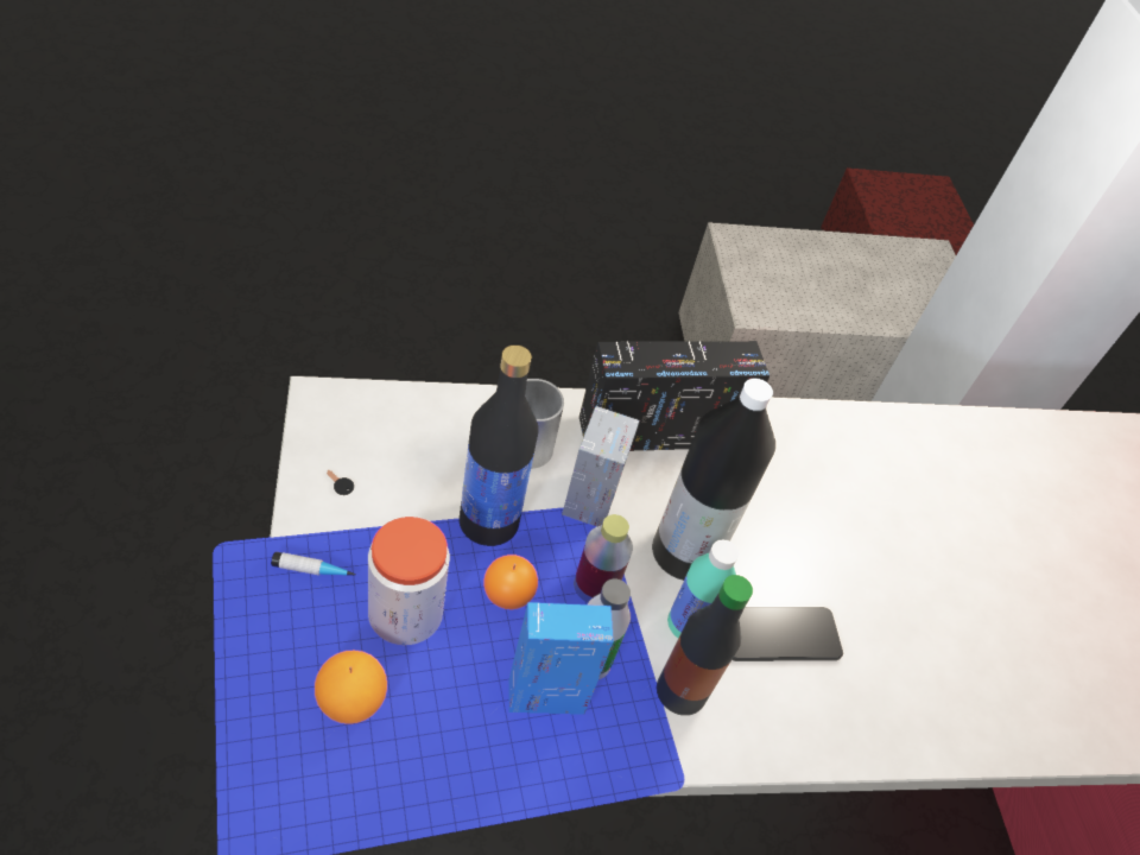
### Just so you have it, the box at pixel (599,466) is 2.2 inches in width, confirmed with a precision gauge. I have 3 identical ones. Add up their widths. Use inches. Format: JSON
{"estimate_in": 6.6}

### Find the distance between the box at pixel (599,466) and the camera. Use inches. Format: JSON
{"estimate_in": 46.8}

